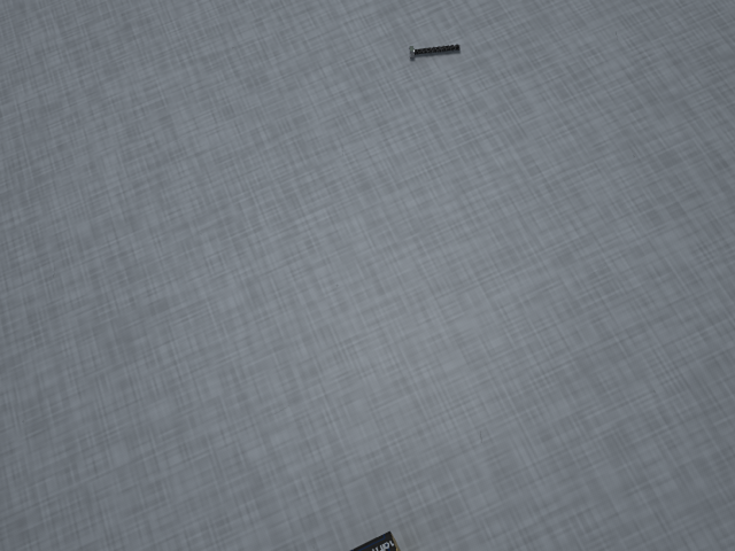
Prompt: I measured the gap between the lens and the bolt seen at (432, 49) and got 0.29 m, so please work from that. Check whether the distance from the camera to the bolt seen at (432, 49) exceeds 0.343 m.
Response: no

